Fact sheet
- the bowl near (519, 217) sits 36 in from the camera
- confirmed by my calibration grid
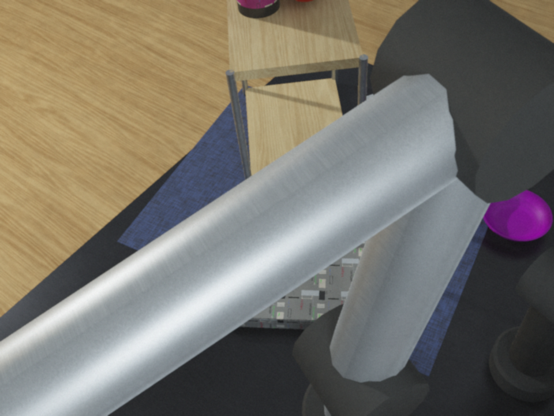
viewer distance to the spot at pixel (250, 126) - 42 in
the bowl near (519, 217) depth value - 36 in
